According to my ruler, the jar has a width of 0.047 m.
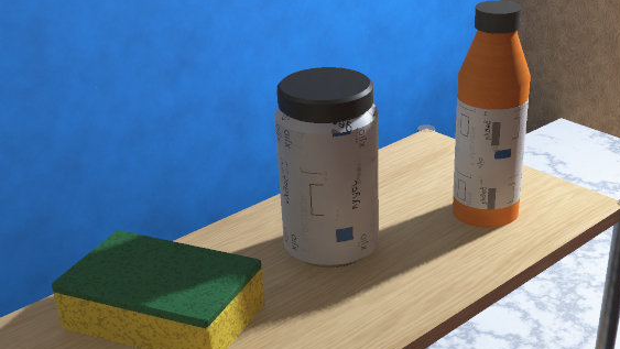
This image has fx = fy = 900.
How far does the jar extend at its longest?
0.096 m.
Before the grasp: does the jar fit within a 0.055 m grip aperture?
Yep.
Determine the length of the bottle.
0.116 m.
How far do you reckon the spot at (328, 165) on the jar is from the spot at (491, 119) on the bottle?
0.09 m.
